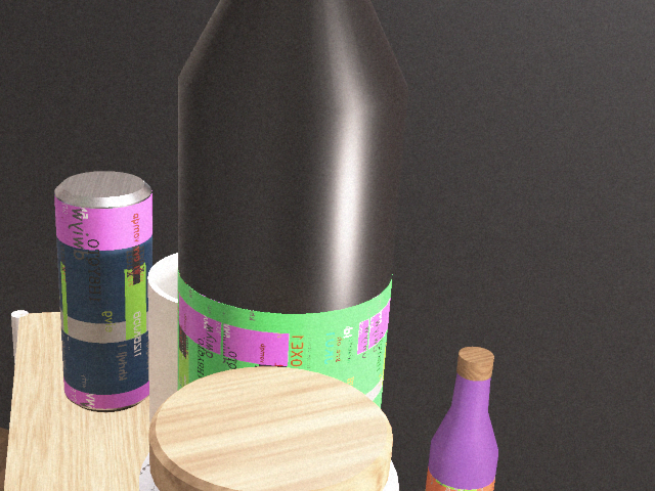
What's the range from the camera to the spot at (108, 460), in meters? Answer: The depth of the spot at (108, 460) is 0.543 metres.
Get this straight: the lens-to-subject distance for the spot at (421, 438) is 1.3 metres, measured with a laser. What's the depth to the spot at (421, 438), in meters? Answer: Measured from the camera, the spot at (421, 438) is 1.3 metres away.
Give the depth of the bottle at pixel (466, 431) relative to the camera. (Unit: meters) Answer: The depth of the bottle at pixel (466, 431) is 0.91 metres.
